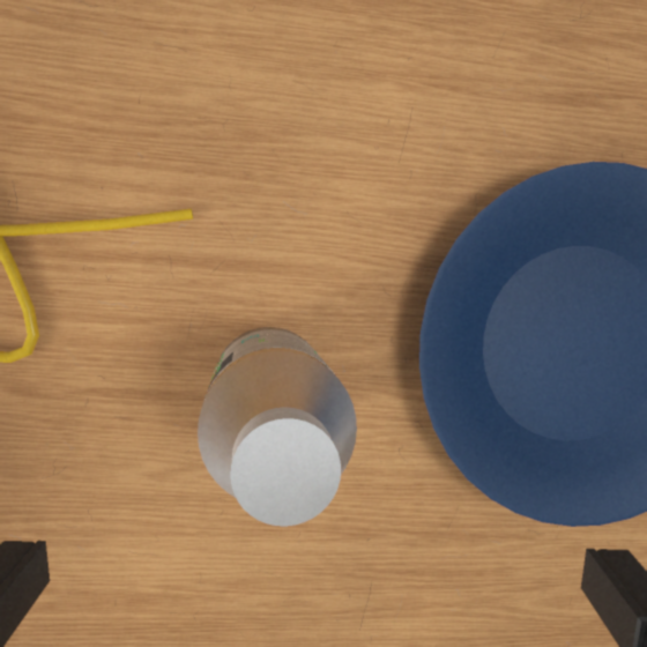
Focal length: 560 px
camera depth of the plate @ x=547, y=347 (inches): 11.7
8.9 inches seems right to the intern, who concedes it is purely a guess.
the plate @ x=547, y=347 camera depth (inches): 11.7
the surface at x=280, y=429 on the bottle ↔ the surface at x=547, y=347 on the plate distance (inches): 7.7
